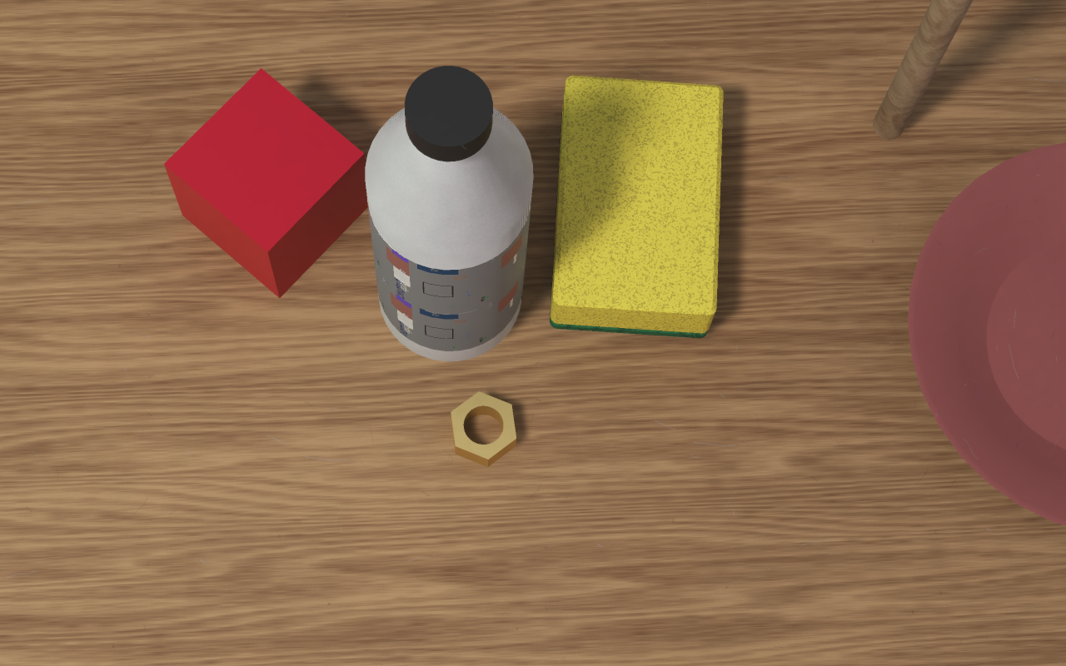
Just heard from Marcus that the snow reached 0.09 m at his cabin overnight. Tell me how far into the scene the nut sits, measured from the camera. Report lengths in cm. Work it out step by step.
True size: about 2.6 cm
Endpoints: (452, 433), (514, 425)
Apparent size = sqrt((514 - 452)^2 + (433 - 425)^2) = 63 px
Focal length: about 1980 px
Distance = focal length * true size / apparent size = 1980 * 2.6 / 63 = 81.7 cm
